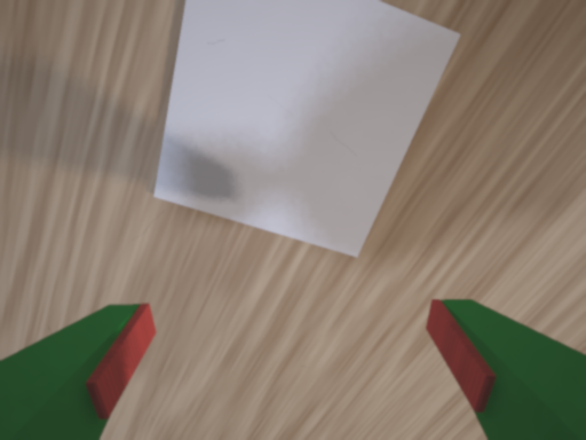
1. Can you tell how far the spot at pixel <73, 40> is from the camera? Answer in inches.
~4 inches
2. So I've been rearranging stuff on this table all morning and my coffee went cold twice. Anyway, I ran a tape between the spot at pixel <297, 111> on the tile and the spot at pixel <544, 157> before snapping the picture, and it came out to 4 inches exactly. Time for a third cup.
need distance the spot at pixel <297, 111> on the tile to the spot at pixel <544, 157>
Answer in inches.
4 inches
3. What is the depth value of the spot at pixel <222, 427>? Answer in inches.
~7.2 inches
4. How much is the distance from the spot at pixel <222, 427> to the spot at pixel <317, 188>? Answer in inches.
~6.3 inches
